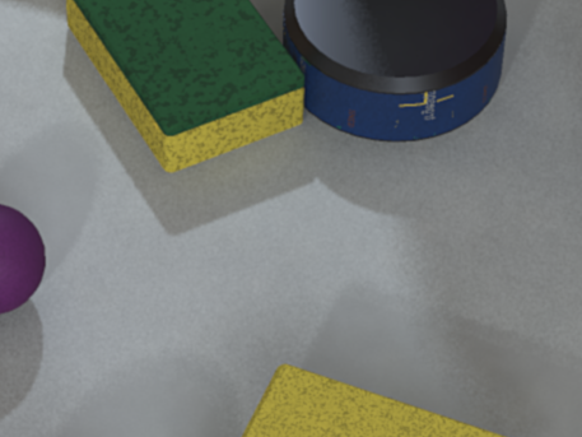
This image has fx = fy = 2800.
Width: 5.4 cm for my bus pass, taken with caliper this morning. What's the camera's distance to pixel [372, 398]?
Roughly 93.9 cm
